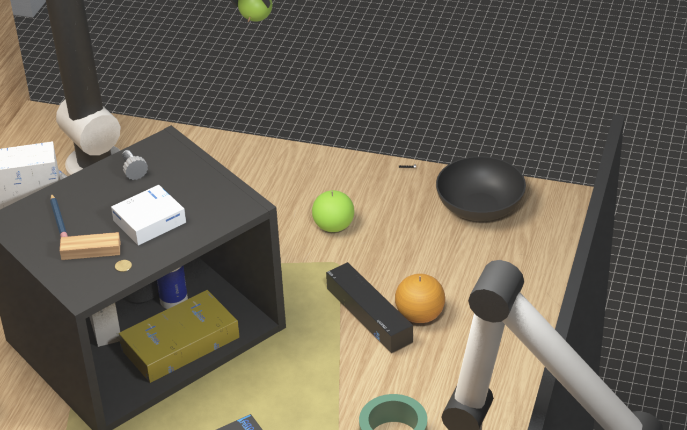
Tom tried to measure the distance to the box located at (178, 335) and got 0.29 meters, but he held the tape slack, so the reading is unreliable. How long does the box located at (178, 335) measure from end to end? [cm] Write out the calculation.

Distance ≈ 254.3 cm
Edges: (130, 359), (227, 310)
Size in the image = √((227 − 130)² + (359 − 310)²) = 109 px
Focal length ≈ 1560 px
Real size = distance × size in the image ÷ focal length = 254.3 × 109 ÷ 1560 = 17.8 cm
